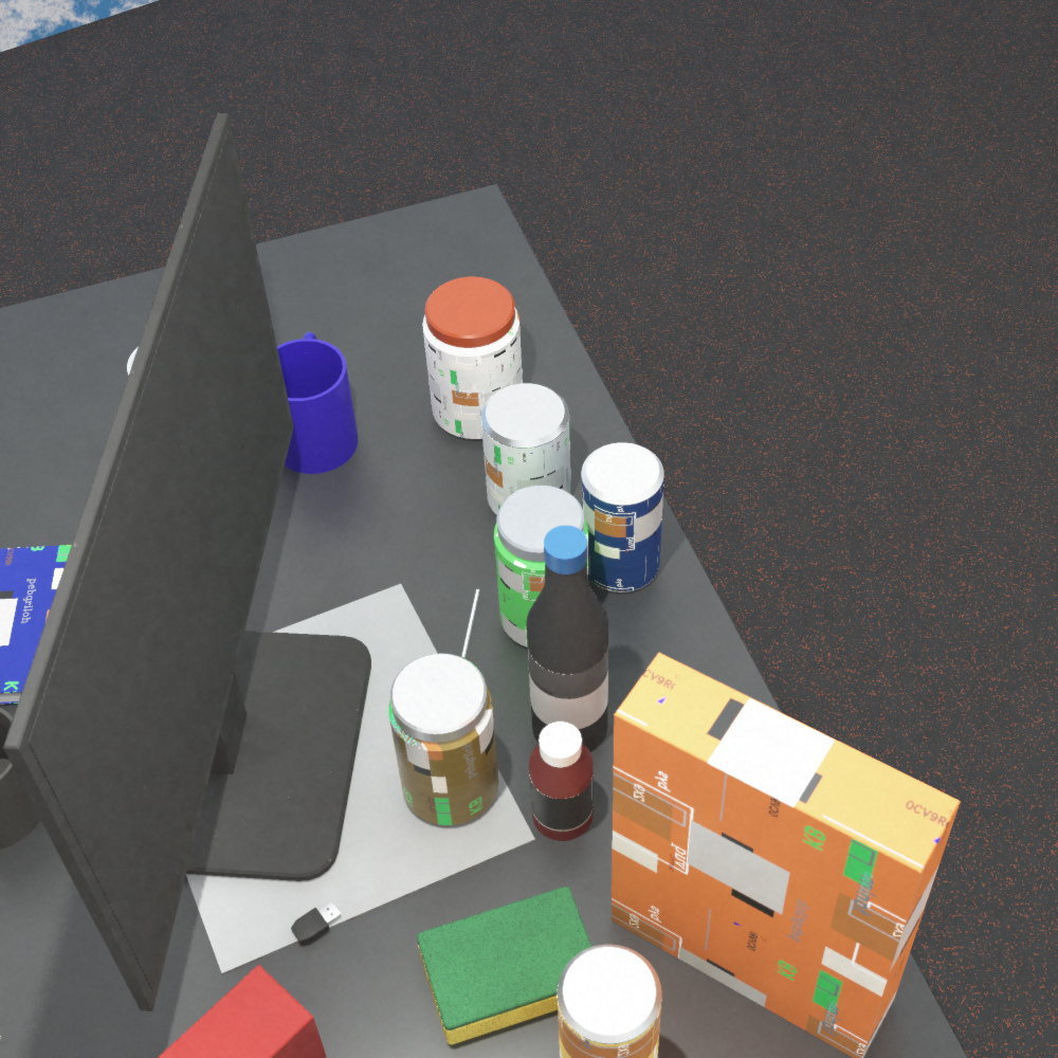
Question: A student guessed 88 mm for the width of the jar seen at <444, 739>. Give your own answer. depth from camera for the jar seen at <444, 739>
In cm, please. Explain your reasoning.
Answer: Physical size ≈ 7.3 cm
Edges: (393, 744), (494, 734)
Size in the image = √((494 - 393)² + (744 - 734)²) = 101 px
Focal length ≈ 1640 px
Depth = focal length · physical size / size in the image = 1640 · 7.3 / 101 = 118.5 cm
